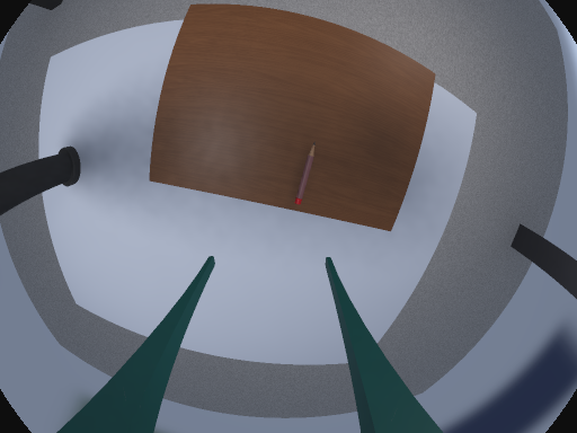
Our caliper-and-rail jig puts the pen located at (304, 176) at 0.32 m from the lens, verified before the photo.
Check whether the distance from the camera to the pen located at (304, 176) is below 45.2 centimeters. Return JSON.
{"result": true}
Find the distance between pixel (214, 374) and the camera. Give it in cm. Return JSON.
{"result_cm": 183.8}
